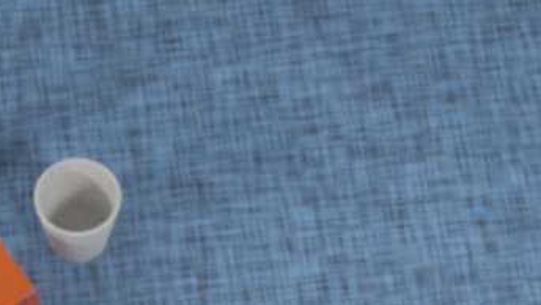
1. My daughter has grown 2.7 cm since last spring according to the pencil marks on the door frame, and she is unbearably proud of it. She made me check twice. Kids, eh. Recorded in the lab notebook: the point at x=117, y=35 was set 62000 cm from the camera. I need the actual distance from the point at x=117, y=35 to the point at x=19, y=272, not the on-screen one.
They're about 30 cm apart.
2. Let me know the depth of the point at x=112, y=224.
Approximately 194 cm.
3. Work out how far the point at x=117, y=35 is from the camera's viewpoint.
It looks closer to 209 cm, so I'd double-check that 62000 cm.
